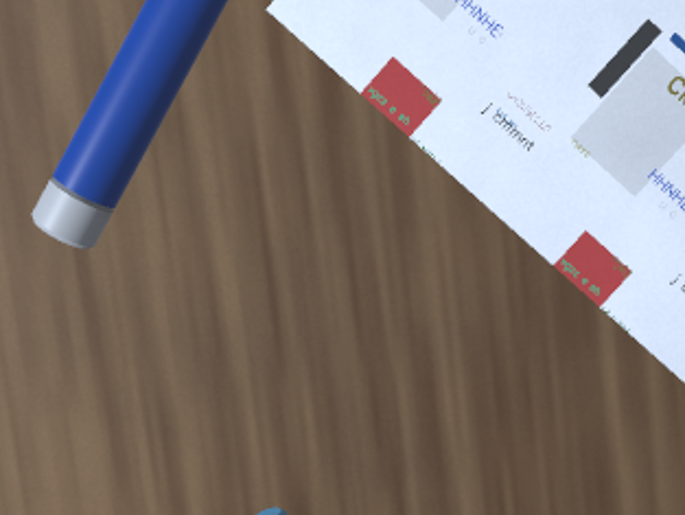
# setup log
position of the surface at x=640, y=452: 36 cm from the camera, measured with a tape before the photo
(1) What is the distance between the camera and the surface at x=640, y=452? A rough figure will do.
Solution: 36 cm
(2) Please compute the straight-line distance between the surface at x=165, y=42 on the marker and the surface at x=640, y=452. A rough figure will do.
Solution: 18 cm
